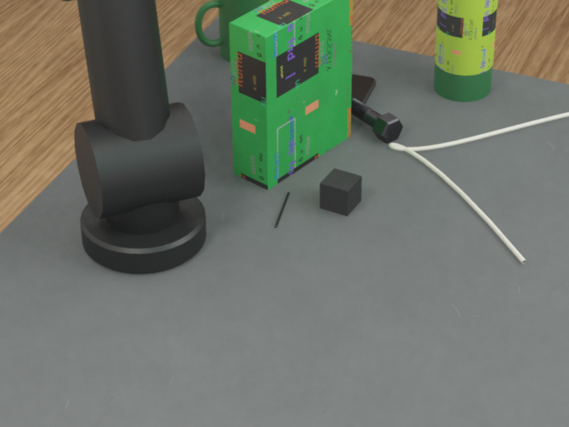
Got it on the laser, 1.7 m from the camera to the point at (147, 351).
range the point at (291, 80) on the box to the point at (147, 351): 0.4 m
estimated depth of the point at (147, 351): 1.7 m
